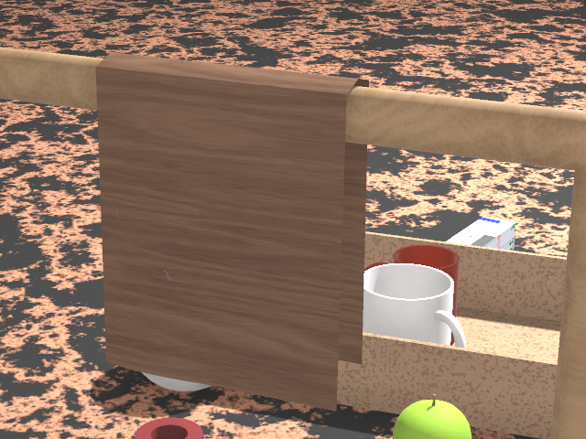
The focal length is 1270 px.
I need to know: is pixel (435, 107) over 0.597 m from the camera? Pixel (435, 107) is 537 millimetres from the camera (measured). no
